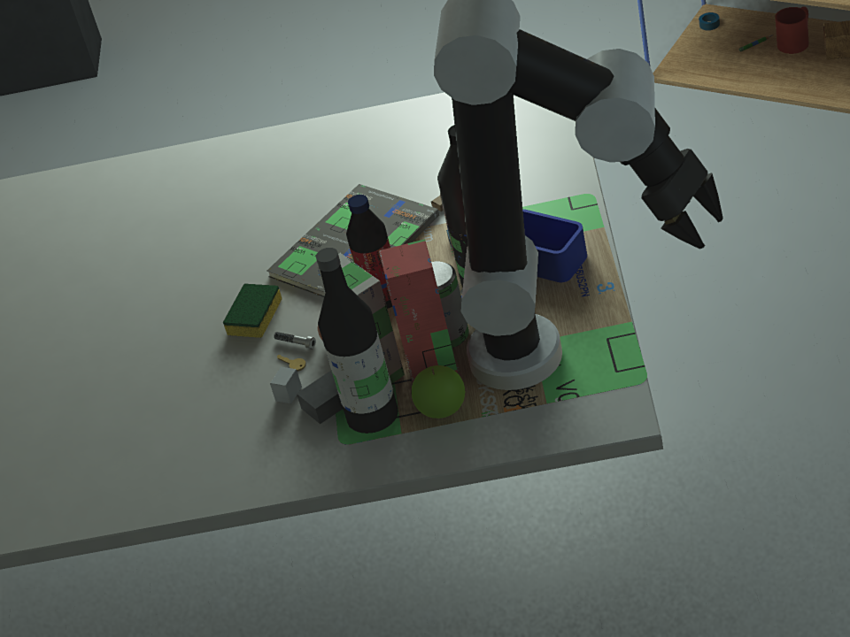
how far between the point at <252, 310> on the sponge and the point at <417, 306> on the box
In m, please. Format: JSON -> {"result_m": 0.37}
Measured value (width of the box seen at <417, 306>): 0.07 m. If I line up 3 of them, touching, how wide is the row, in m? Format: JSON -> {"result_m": 0.21}
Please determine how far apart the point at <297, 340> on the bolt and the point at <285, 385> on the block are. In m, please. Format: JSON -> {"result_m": 0.13}
